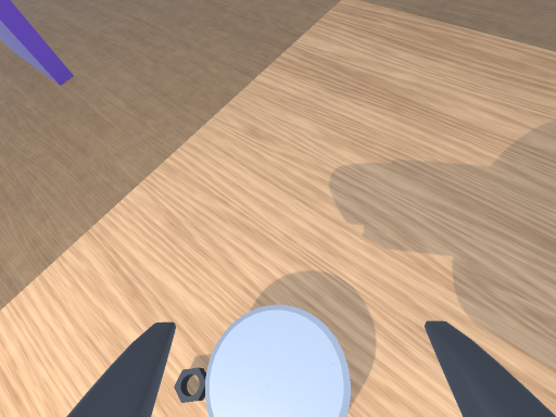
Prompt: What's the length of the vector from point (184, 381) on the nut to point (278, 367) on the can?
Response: 7.5 centimeters

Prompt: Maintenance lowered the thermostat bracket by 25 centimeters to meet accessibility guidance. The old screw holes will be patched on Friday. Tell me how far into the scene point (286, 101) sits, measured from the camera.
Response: 33.6 centimeters

